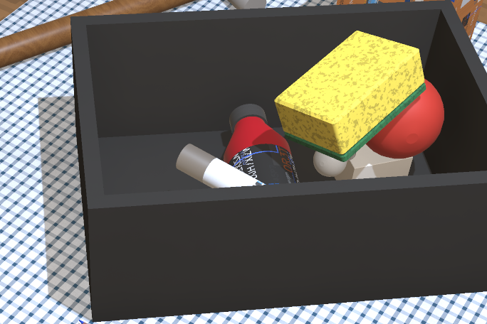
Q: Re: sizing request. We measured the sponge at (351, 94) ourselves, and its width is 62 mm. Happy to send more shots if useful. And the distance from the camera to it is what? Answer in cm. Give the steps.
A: Real size = 6.2 cm (as stated)
Endpoints: (322, 59), (381, 128)
Size in pixels = sqrt((381 - 322)**2 + (128 - 59)**2) = 91 px
Focal length ~ 1030 px
Depth = focal length * real size / size in pixels = 1030 * 6.2 / 91 = 70.2 cm
